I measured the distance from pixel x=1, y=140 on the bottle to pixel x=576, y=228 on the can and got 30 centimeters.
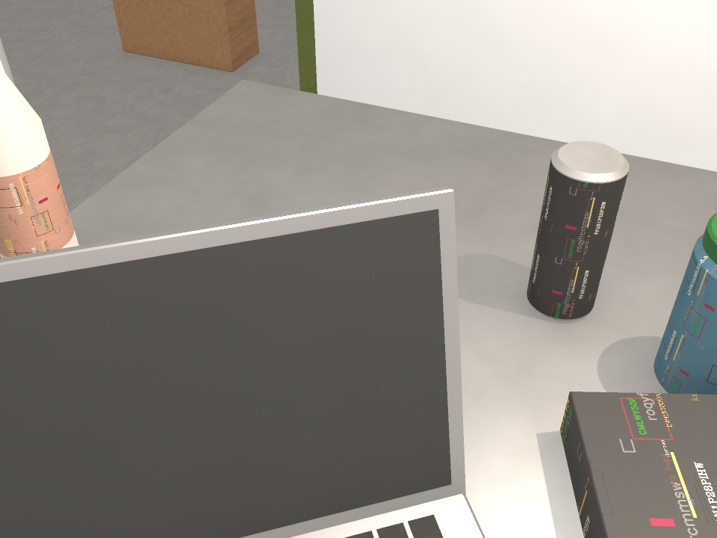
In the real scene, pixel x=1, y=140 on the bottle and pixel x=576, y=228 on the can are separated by 30 centimeters, point to point.
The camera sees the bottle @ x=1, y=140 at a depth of 38 centimeters.
